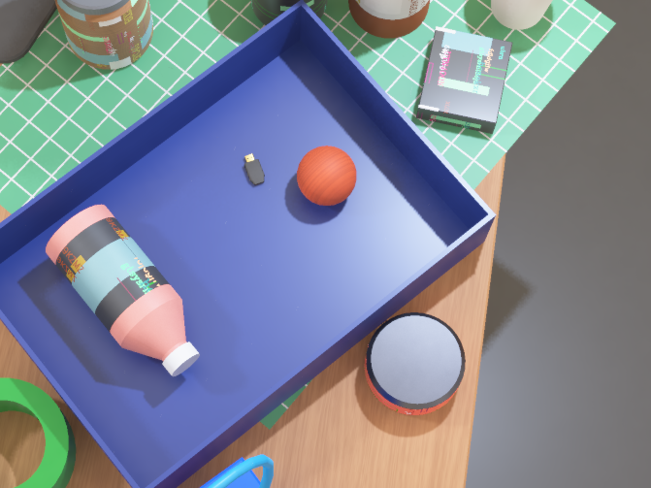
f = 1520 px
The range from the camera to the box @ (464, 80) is 1.4 m.
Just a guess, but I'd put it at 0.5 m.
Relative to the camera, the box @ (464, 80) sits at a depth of 1.4 m.
